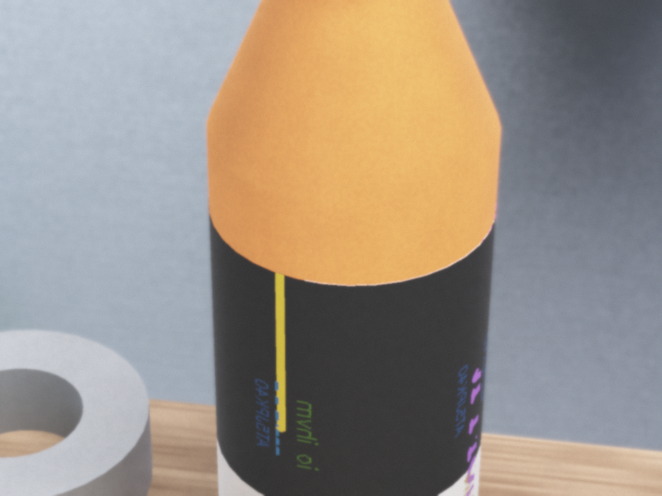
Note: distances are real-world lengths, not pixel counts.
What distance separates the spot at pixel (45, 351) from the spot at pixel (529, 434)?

1322 millimeters

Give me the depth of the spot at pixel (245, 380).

376 millimeters

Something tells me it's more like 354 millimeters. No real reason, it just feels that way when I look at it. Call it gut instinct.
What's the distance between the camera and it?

376 millimeters

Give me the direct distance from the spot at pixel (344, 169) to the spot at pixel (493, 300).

1595 millimeters

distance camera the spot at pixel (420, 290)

356 millimeters

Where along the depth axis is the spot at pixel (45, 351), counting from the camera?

469 millimeters

